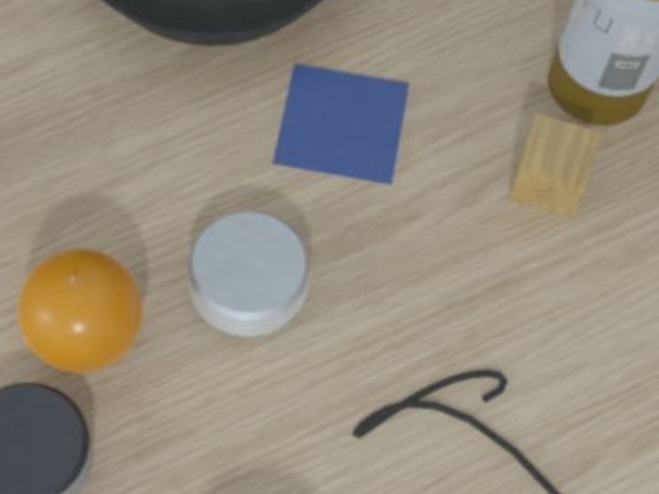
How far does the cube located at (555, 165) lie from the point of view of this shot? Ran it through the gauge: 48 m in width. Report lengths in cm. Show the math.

48 m can't be right, so I'll go by the picture.
Physical span ~ 4.8 cm
Edge pixels: (520, 156), (588, 175)
Span in the image = sqrt((588 - 520)**2 + (175 - 156)**2) = 71 px
Focal length ~ 1380 px
Depth = focal length * physical span / span in the image = 1380 * 4.8 / 71 = 93.3 cm
